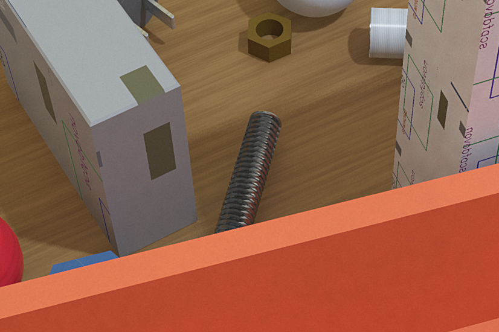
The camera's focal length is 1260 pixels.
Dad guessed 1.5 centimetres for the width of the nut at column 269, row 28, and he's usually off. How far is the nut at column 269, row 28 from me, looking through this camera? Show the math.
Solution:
Real span: about 1.6 cm
Endpoints: (247, 37), (291, 37)
Span in the image = 291 - 247 = 44 px
Distance = focal length * real span / span in the image = 1260 * 1.6 / 44 = 45.8 cm
